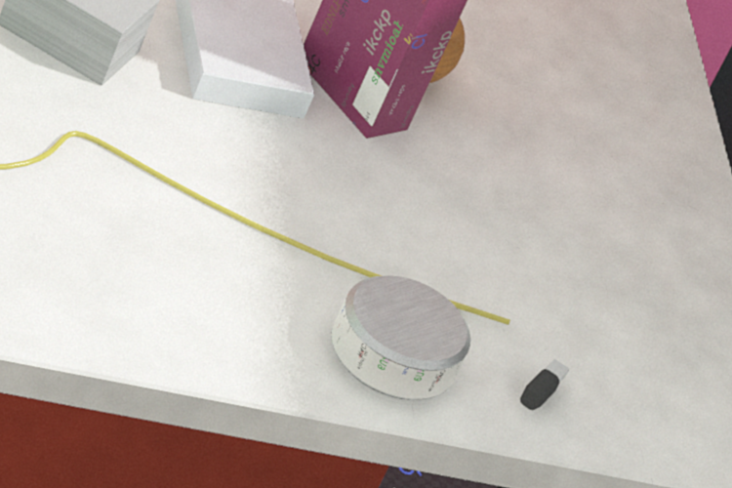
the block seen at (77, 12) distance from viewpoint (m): 2.19
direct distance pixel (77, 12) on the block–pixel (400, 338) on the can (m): 0.33
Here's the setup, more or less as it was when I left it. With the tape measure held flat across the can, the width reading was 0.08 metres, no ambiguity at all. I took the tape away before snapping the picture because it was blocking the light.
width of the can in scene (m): 0.08
